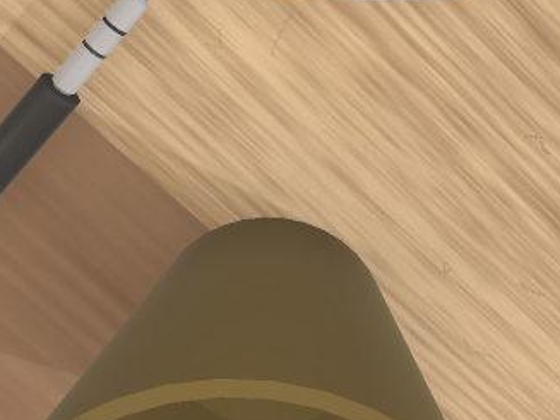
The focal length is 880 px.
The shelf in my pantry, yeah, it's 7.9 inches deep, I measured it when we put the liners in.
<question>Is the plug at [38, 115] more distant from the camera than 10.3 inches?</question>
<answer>no</answer>
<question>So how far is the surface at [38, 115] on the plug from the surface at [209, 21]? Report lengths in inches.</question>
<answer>1.8 inches</answer>
